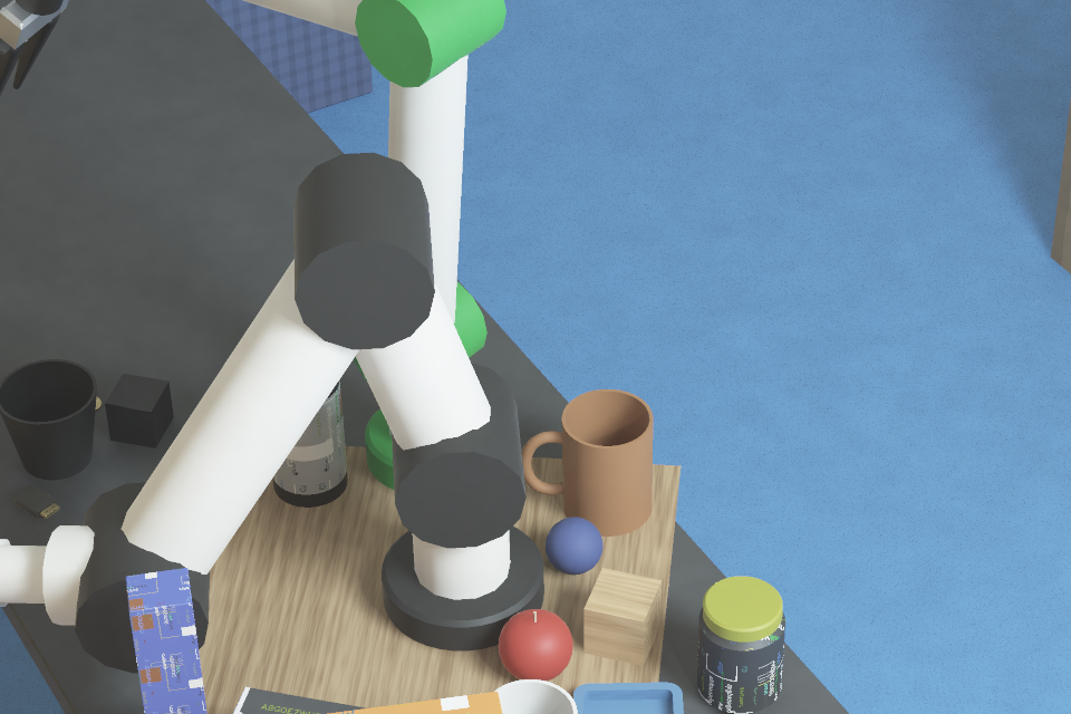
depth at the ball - 2.3 m
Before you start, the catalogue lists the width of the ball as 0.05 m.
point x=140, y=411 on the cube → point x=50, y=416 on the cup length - 0.1 m
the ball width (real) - 0.05 m
